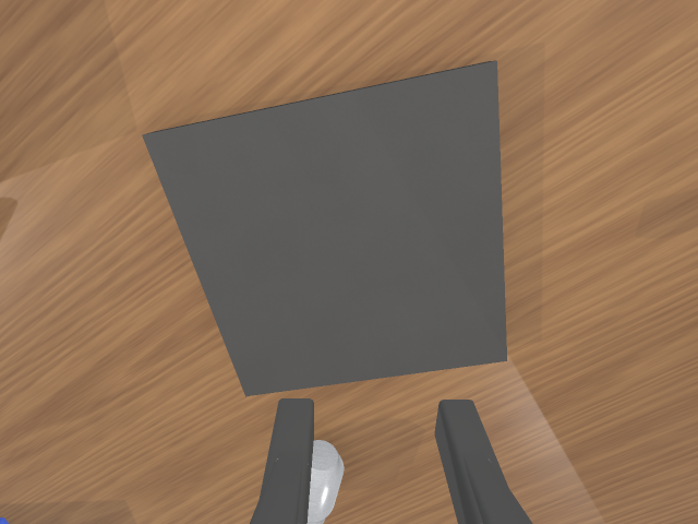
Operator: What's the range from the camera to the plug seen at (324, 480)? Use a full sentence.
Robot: The plug seen at (324, 480) has a depth from the camera of 169 millimeters.
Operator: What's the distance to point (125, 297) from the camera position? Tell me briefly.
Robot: Measured from the camera, point (125, 297) is 157 millimeters away.
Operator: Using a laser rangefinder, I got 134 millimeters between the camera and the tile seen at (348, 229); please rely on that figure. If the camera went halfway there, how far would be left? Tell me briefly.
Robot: Going by the figure you gave, it's 67 millimeters.
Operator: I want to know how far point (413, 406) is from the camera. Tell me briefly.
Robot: The z-distance from the camera to point (413, 406) is 177 millimeters.
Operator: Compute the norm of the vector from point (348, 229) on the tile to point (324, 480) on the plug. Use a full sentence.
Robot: In the real scene, point (348, 229) on the tile and point (324, 480) on the plug are separated by 108 millimeters, point to point.
